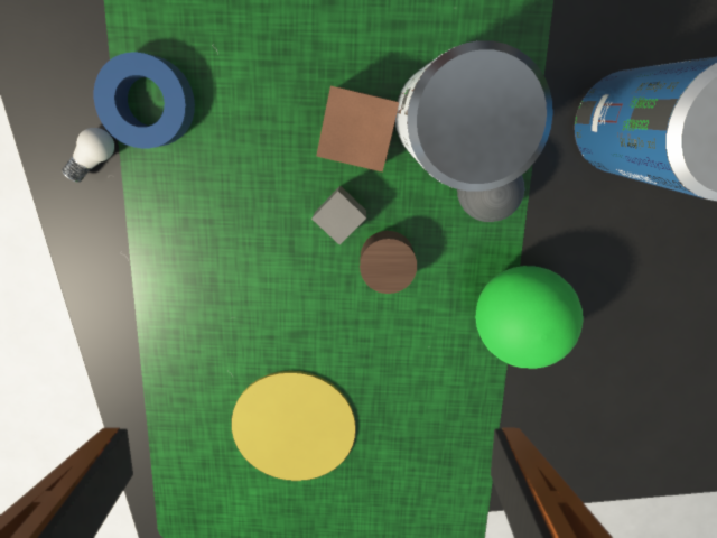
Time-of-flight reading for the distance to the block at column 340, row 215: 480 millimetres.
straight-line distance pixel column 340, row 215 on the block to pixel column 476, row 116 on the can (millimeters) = 185
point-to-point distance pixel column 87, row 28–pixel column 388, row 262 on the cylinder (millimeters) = 344
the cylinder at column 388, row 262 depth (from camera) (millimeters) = 494
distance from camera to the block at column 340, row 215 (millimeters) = 480
